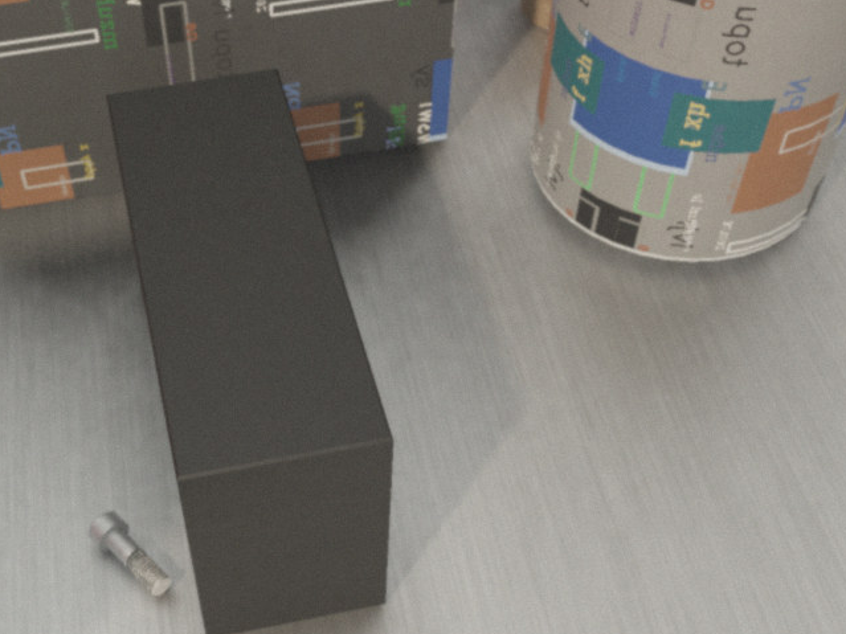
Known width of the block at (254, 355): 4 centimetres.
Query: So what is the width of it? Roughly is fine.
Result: 4 centimetres
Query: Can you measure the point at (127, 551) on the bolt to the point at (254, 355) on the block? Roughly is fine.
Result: 7 centimetres
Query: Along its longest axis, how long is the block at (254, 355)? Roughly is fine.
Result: 13 centimetres
